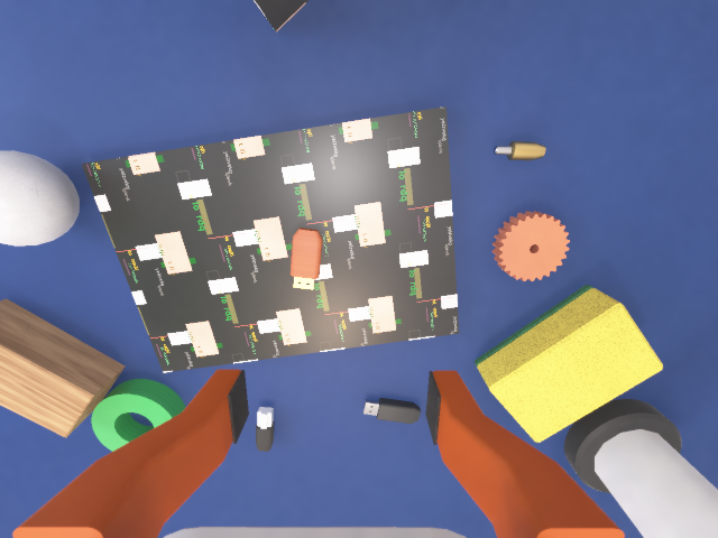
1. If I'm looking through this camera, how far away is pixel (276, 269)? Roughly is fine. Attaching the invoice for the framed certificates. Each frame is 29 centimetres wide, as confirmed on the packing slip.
25 centimetres
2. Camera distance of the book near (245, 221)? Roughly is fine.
23 centimetres
